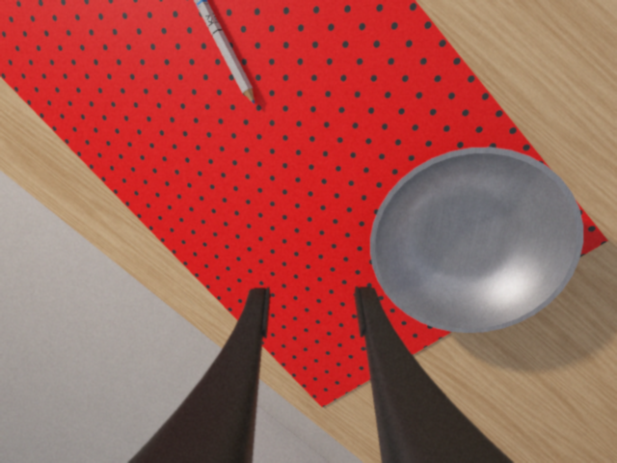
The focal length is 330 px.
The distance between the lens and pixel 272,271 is 25.3 cm.
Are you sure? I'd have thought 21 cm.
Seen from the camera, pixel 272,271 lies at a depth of 25.3 cm.
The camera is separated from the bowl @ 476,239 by 21.1 cm.
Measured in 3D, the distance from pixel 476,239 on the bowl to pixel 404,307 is 6.3 cm.
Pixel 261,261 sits 25.2 cm from the camera.
